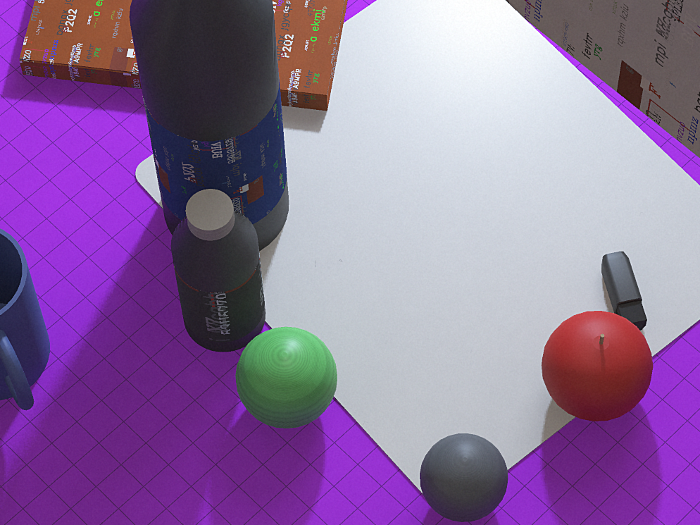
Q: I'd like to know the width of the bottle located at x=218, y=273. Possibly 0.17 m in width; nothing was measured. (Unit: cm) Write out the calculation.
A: Distance ~ 145.8 cm
Edge pixels: (176, 277), (260, 263)
Size in the image = sqrt((260 - 176)**2 + (277 - 263)**2) = 85 px
Focal length ~ 2260 px
Real size = distance * size in the image / focal length = 145.8 * 85 / 2260 = 5.5 cm
